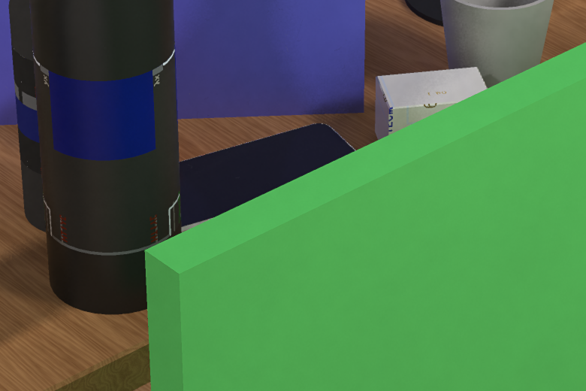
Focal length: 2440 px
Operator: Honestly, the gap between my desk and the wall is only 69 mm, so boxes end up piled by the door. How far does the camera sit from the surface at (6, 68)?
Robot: Approx. 1508 mm.
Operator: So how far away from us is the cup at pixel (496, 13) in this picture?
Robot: Approx. 1488 mm.
